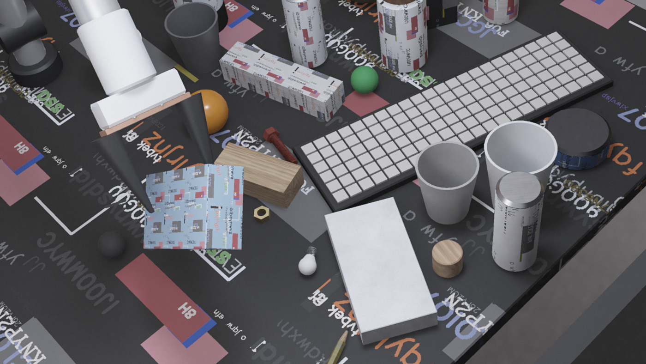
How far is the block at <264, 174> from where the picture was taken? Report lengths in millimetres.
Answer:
1205
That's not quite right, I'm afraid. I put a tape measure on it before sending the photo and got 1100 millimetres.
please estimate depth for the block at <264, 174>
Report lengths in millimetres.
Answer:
1100
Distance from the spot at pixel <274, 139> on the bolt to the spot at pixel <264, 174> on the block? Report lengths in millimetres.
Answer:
74
